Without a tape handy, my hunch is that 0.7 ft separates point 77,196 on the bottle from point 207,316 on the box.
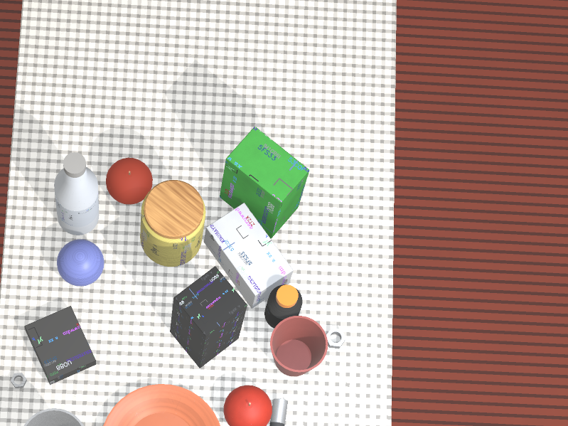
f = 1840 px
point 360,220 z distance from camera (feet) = 8.8
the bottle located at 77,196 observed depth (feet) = 8.2
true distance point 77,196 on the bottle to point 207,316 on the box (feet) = 0.8
